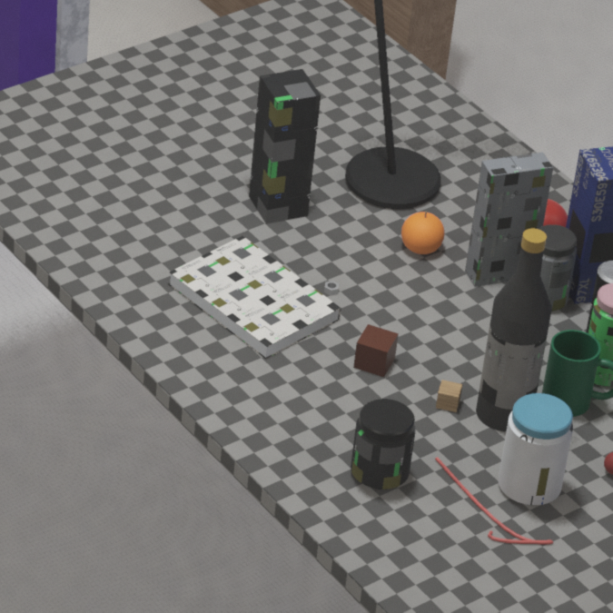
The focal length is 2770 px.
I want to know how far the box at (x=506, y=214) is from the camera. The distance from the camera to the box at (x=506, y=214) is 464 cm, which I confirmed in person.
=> 464 cm
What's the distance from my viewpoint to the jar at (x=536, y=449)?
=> 422 cm
